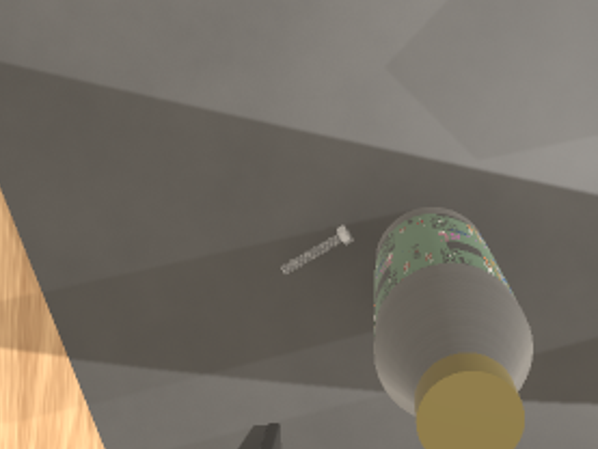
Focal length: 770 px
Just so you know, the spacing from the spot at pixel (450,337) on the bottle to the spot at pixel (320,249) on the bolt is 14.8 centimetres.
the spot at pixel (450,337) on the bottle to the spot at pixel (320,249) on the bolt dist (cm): 14.8
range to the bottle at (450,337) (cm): 23.2
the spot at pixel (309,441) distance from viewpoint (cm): 40.4
